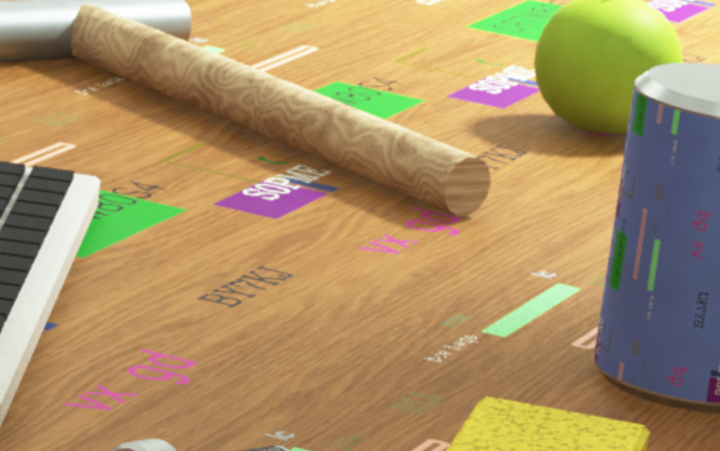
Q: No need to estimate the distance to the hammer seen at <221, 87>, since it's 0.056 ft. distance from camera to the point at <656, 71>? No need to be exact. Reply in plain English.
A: Close to 5 ft.
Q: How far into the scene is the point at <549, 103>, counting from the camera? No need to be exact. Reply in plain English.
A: Close to 6 ft.
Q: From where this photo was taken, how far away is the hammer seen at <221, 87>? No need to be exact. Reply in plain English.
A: About 6 ft, going by the photo. Is 0.056 ft a typo?
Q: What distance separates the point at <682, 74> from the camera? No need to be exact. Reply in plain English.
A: 5 ft, roughly.
